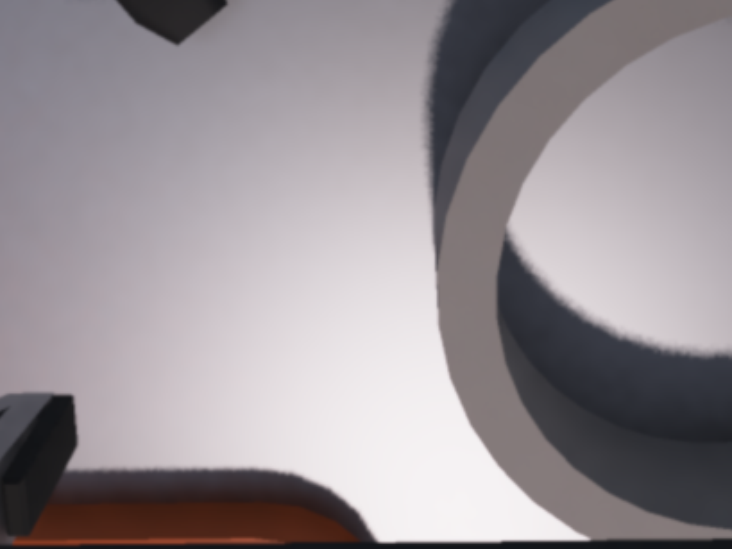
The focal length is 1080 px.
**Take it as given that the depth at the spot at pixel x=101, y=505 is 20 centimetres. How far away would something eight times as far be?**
160 centimetres.

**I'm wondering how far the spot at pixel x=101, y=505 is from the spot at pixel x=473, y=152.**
10 centimetres.

